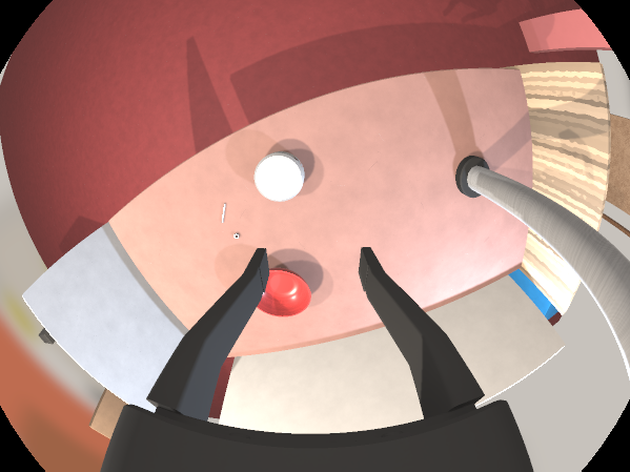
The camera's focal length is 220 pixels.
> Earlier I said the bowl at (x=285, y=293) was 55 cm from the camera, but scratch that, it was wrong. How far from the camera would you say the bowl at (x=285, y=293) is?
Approximately 51 cm.
